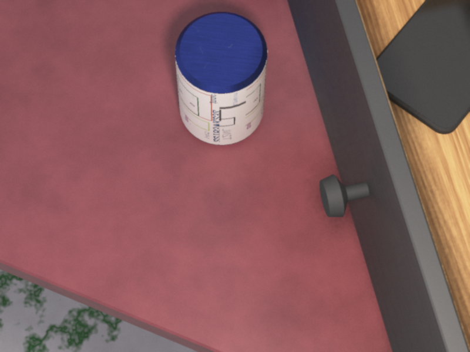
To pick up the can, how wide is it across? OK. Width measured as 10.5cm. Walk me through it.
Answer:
True size = 10.5 cm (given)
So the width is 10.5 cm.
